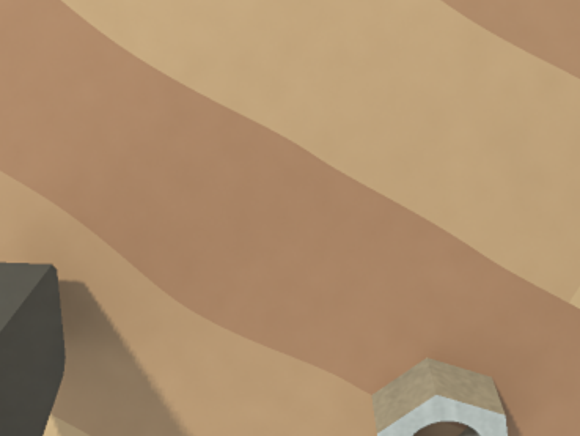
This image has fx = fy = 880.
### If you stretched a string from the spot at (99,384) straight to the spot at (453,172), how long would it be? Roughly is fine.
5cm

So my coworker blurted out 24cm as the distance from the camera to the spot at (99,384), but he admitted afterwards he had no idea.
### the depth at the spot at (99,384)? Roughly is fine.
12cm

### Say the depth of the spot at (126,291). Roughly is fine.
11cm

